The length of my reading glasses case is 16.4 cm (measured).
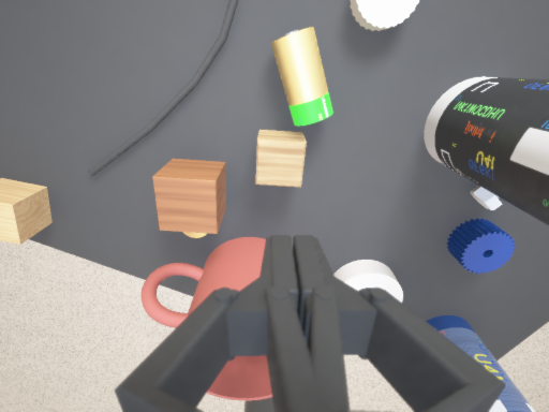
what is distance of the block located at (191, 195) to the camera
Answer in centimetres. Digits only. 18
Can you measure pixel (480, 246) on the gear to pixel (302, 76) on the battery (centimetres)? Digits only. 18.9
